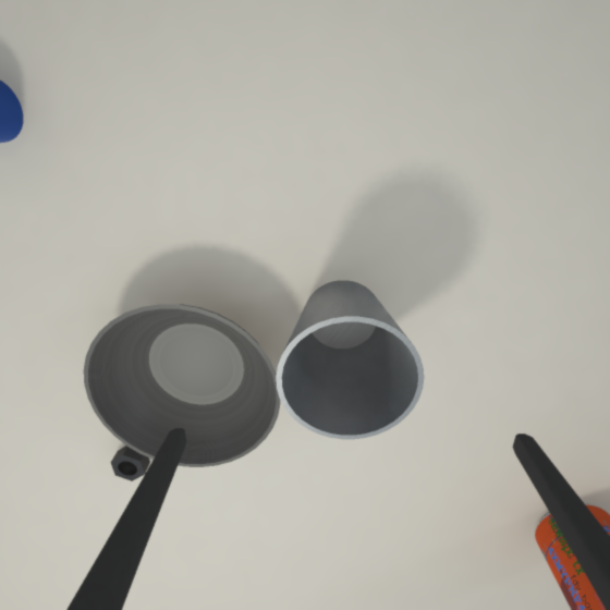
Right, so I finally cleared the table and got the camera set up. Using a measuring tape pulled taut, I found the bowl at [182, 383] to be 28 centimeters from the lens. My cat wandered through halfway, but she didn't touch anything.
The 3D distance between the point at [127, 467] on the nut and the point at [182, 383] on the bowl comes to 9.2 centimeters.
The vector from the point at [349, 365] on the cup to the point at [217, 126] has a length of 15.3 centimeters.
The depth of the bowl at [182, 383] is 28 centimeters.
